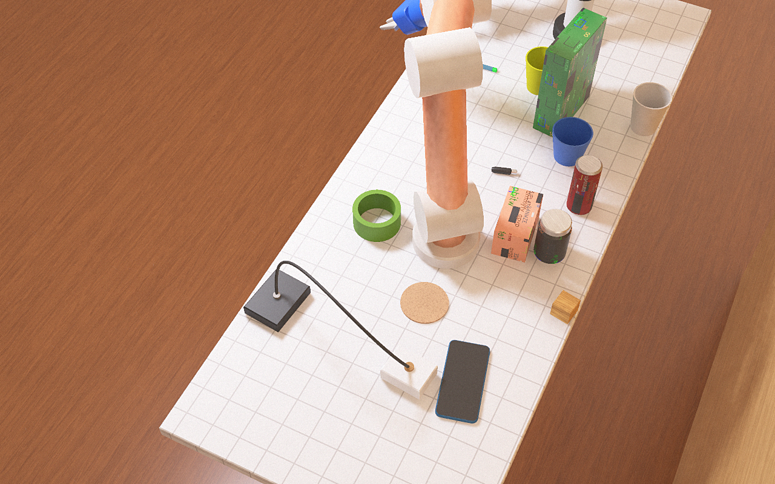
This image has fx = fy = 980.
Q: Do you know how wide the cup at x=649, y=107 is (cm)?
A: 7
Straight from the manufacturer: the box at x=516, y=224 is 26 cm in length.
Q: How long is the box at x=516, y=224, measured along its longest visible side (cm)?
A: 26
